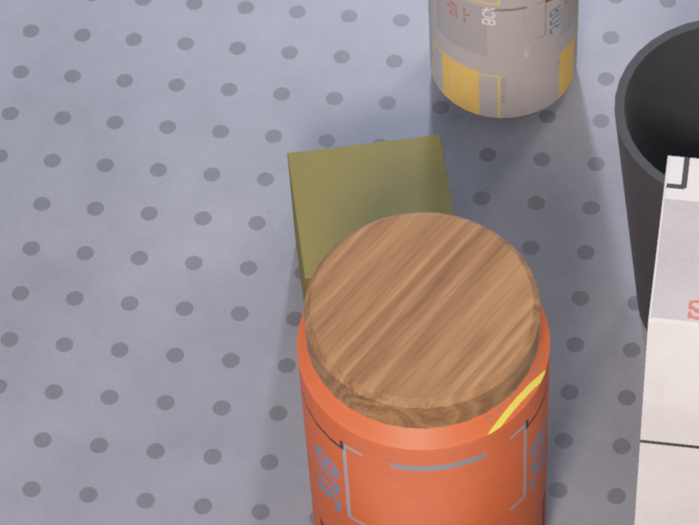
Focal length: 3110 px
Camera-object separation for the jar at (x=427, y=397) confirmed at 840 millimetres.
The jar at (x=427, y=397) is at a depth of 840 millimetres.
